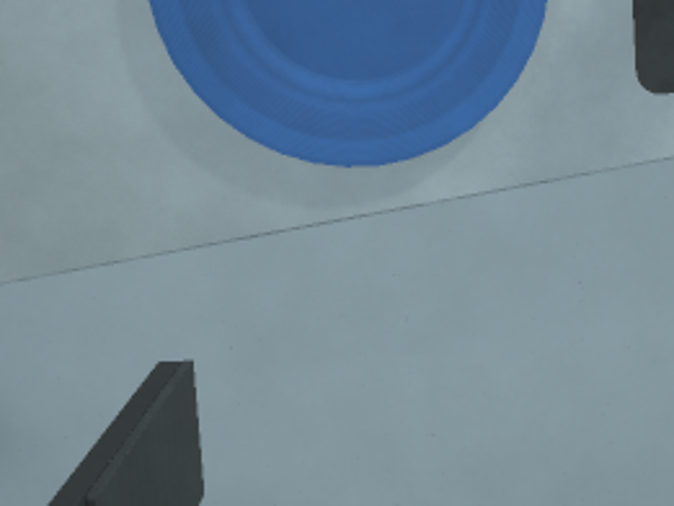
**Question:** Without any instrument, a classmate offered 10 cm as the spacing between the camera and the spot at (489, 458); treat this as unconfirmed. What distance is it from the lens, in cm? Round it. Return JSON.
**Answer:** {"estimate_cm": 151}

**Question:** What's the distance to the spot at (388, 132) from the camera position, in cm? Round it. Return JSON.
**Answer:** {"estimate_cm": 45}

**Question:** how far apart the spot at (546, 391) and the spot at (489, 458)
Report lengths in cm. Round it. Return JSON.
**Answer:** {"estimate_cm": 14}

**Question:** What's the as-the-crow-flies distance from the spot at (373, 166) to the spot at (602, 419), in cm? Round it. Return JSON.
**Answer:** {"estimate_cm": 111}

